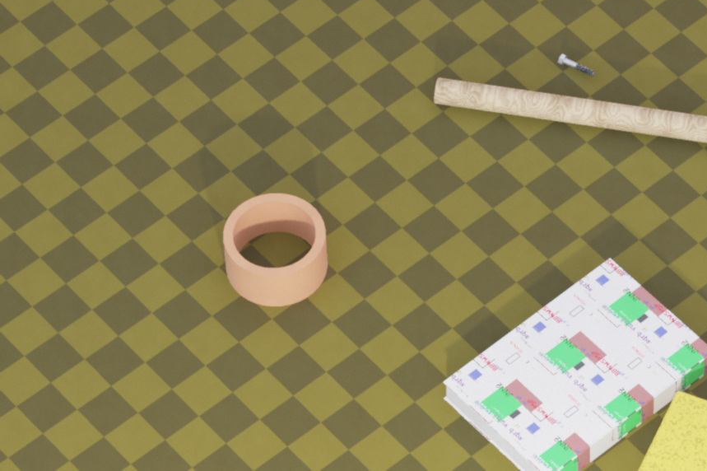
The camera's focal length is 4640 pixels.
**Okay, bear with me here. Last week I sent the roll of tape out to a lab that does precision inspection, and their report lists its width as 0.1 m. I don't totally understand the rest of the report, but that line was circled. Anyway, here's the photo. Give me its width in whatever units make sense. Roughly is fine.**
0.1 m

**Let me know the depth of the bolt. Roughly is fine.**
4.8 m

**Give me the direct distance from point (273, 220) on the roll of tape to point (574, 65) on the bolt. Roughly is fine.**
0.4 m

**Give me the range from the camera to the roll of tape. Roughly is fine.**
4.7 m

